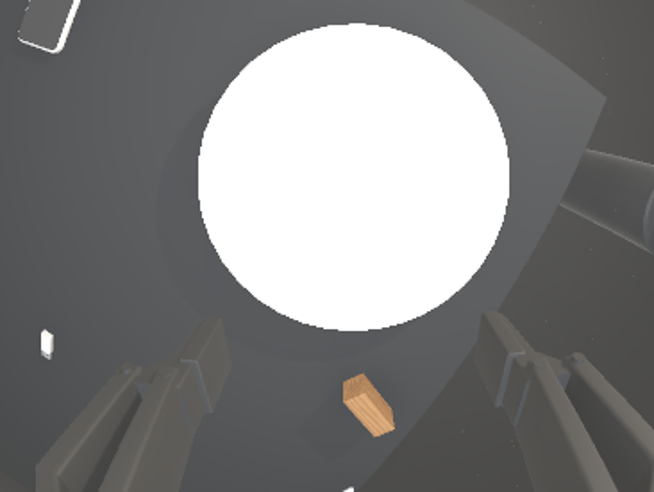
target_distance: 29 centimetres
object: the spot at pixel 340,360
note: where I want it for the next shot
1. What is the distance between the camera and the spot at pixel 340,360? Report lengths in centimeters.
Roughly 34 centimetres
